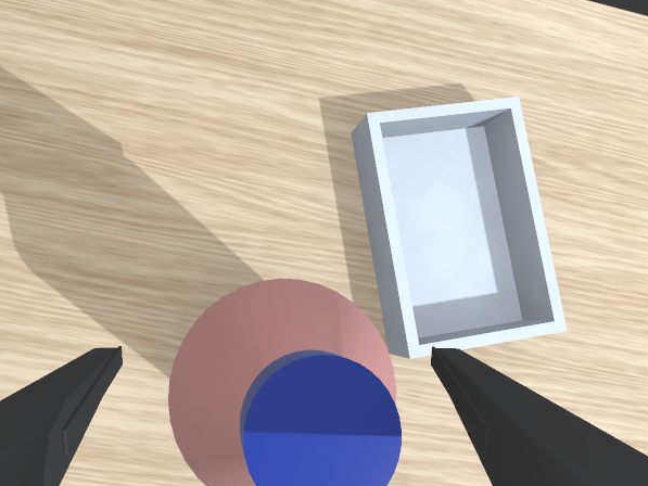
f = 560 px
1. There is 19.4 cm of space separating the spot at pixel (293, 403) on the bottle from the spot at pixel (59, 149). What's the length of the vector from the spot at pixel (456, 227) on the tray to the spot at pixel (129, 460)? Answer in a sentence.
From the spot at pixel (456, 227) on the tray to the spot at pixel (129, 460) it is 17.7 cm.
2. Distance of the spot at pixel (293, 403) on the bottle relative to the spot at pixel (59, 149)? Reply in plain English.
Straight-line distance, the spot at pixel (293, 403) on the bottle to the spot at pixel (59, 149): 19.4 cm.
